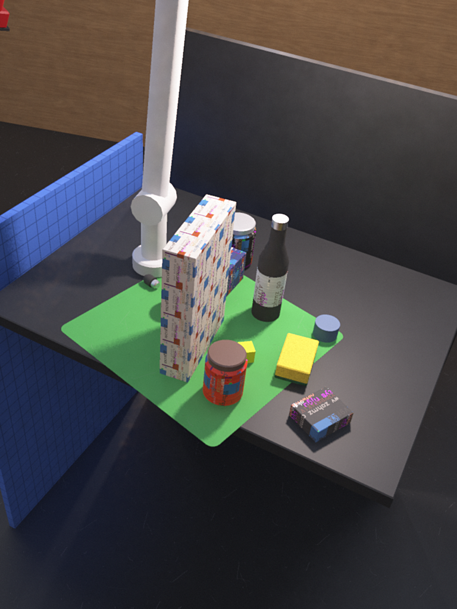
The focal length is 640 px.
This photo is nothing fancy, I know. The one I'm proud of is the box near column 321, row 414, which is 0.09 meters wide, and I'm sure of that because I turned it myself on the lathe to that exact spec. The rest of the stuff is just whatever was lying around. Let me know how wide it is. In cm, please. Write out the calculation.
Actual size ≈ 9.0 cm (as stated)
No estimate is needed, so the answer is 9.0 cm.
